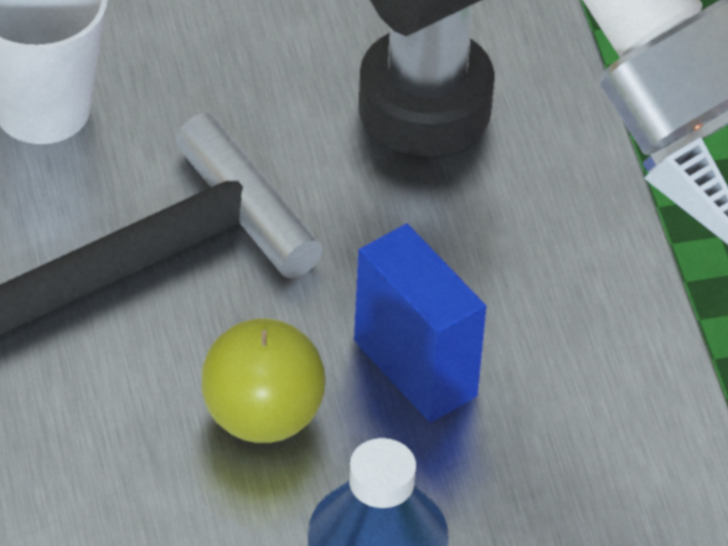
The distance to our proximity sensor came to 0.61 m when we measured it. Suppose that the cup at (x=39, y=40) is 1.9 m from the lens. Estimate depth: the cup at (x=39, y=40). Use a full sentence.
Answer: The distance from the camera to the cup at (x=39, y=40) is 1.9 m.
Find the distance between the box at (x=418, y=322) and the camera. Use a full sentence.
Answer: Measured from the camera, the box at (x=418, y=322) is 1.73 m away.
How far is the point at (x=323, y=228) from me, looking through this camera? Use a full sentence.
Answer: In camera coordinates, the point at (x=323, y=228) has a depth of 1.86 m.
